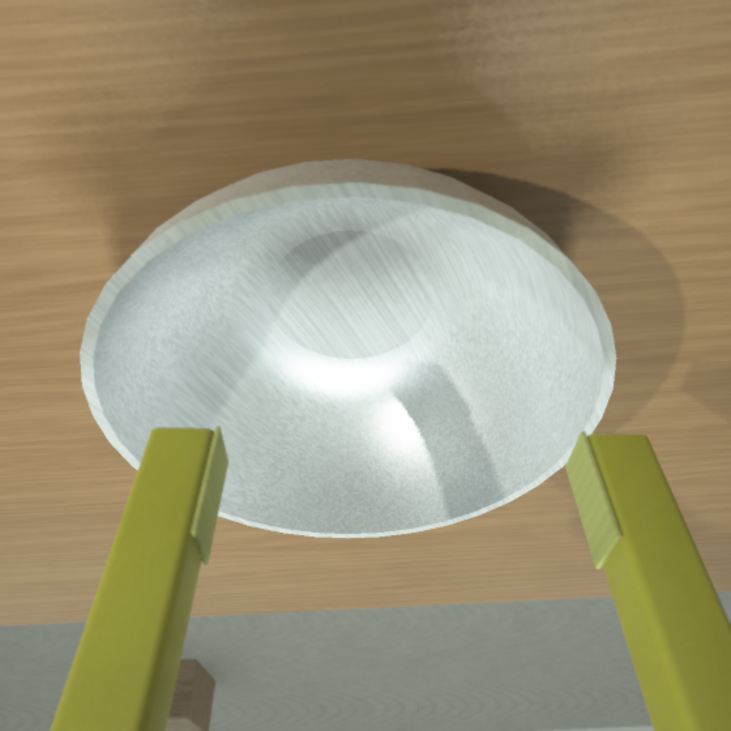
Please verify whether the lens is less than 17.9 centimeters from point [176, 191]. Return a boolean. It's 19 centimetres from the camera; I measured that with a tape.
false
